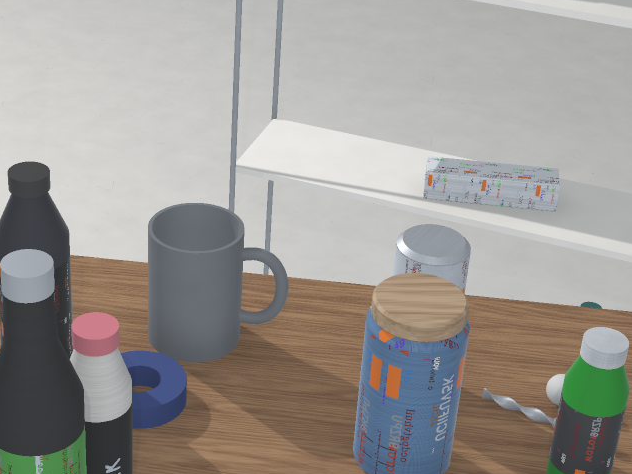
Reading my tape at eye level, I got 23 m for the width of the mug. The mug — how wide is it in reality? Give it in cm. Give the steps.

23 m can't be right, so I'll go by the picture.
Depth ≈ 109.1 cm
Opposite edges: (148, 282), (287, 282)
Size in pixels = 287 - 148 = 139 px
Focal length ≈ 1420 px
True size = depth · size in pixels / focal length = 109.1 · 139 / 1420 = 10.7 cm
